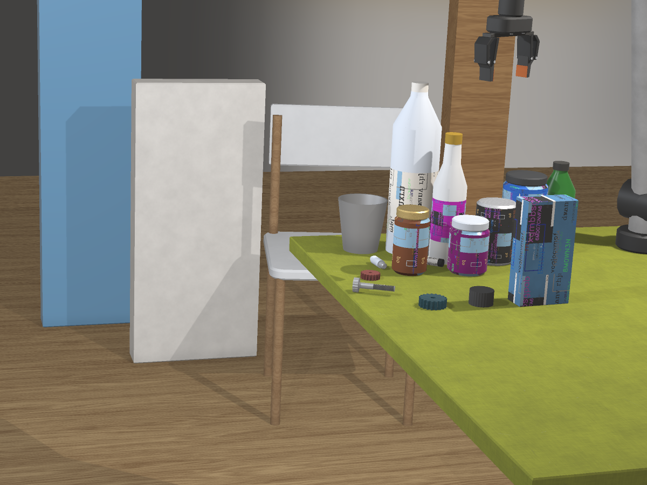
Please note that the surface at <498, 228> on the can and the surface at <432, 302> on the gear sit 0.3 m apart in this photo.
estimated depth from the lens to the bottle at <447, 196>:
2.2 m.
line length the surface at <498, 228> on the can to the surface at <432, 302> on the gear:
0.3 m.
